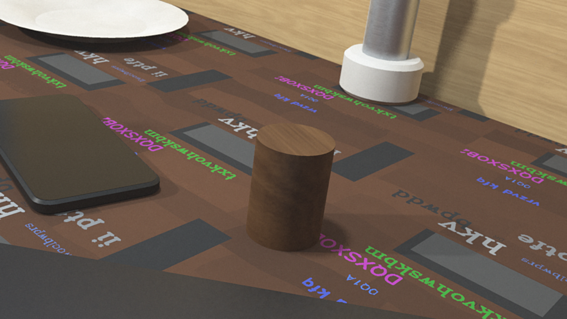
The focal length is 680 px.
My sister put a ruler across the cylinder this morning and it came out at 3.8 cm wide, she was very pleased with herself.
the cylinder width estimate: 3.8 cm.
